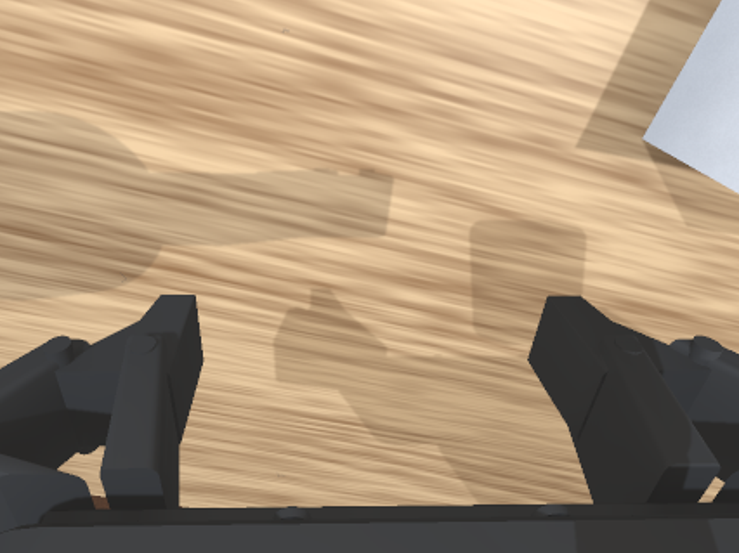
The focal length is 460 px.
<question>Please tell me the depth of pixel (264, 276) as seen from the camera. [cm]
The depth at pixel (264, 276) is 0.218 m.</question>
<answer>21.8</answer>
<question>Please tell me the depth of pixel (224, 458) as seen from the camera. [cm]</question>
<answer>30</answer>
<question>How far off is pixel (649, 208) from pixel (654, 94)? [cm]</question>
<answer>5.3</answer>
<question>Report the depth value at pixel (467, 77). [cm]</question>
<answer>17.3</answer>
